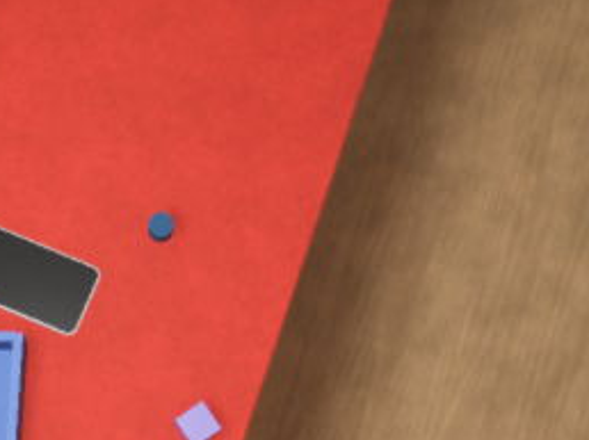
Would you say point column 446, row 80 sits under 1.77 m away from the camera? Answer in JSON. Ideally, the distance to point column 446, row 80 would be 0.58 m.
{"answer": false}

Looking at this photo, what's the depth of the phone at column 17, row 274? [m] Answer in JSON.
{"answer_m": 1.7}

